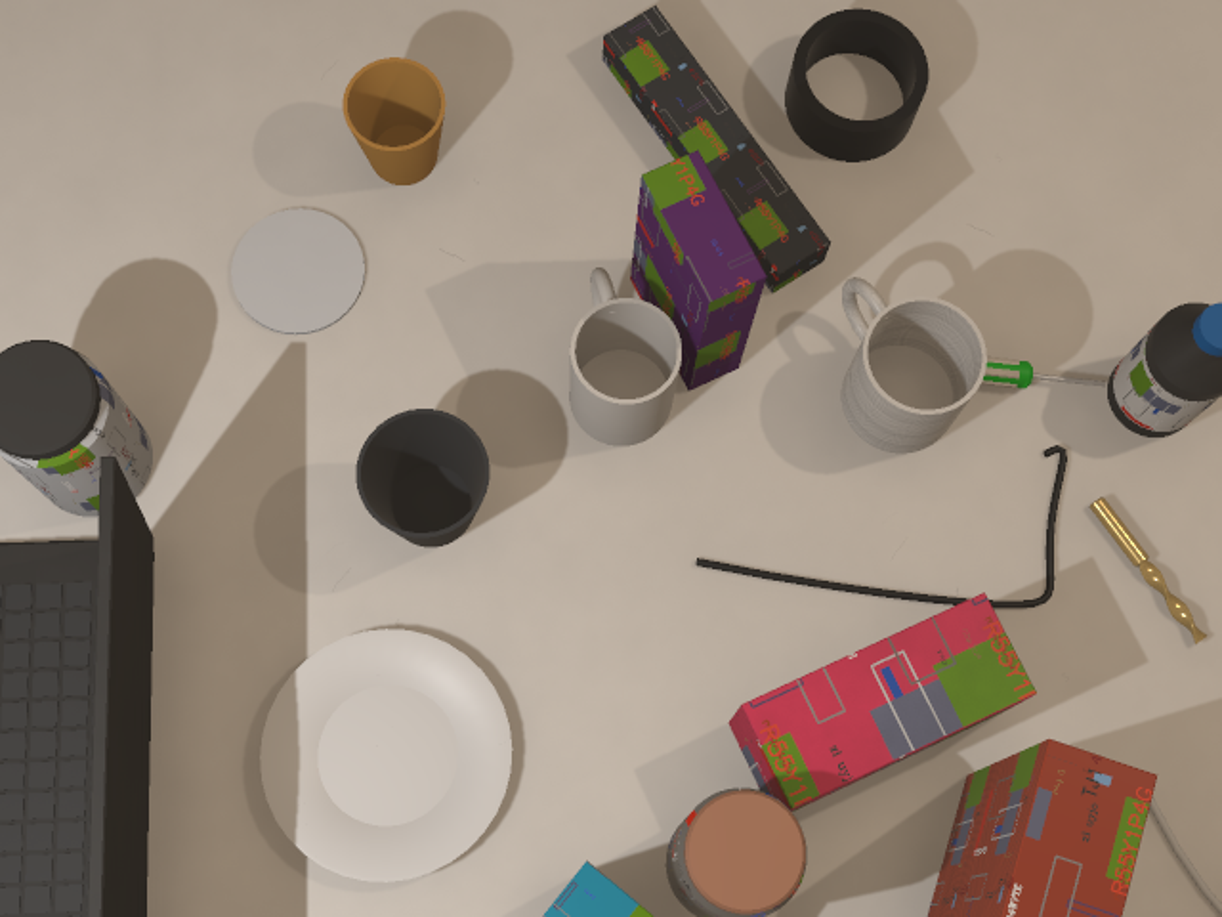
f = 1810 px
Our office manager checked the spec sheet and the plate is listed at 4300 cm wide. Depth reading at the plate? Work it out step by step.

4300 cm can't be right, so I'll go by the picture.
Physical size ≈ 15.7 cm
Opposite edges: (296, 844), (475, 665)
Size in pixels = √((475 - 296)² + (844 - 665)²) = 253 px
Distance from the camera = focal length · physical size / size in pixels = 1810 · 15.7 / 253 = 112.3 cm
